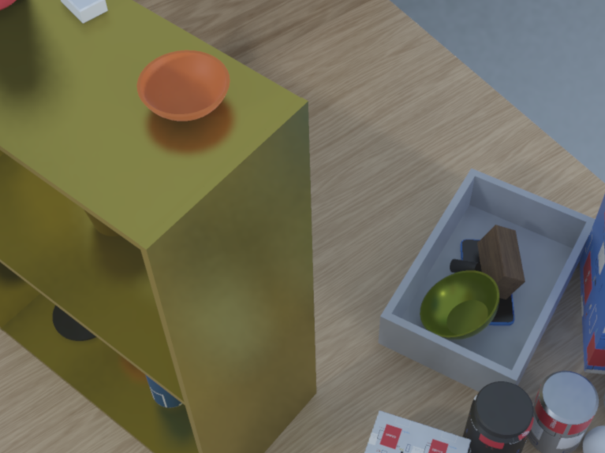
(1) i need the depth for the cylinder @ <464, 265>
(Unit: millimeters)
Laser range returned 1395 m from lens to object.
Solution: Roughly 1395 millimetres. The 1395 m figure must have the wrong number or unit.
